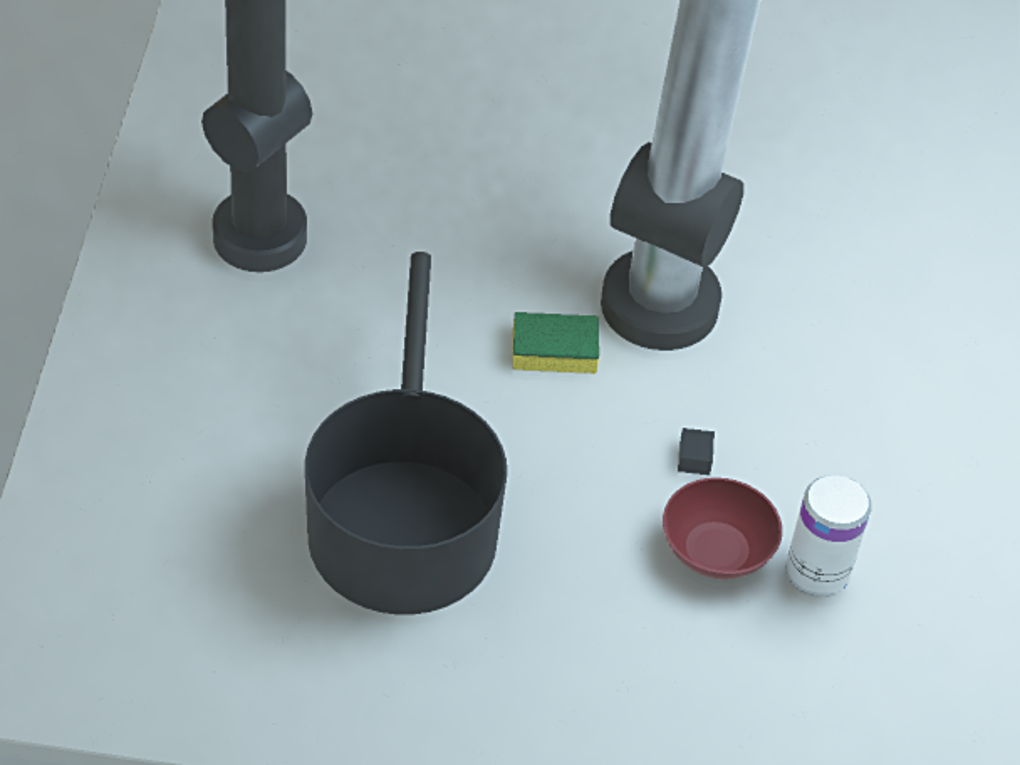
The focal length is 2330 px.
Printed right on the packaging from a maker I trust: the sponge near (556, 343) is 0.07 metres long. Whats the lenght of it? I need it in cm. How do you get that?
Real span = 7.0 cm, as given
There's nothing to calculate: the length is 7.0 cm.
